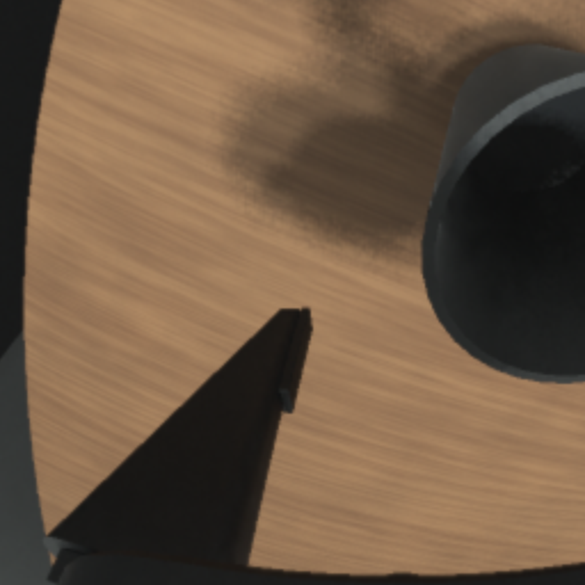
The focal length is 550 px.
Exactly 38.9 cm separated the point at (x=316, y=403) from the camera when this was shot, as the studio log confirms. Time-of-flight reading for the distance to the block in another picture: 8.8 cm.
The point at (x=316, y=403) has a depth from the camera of 38.9 cm.
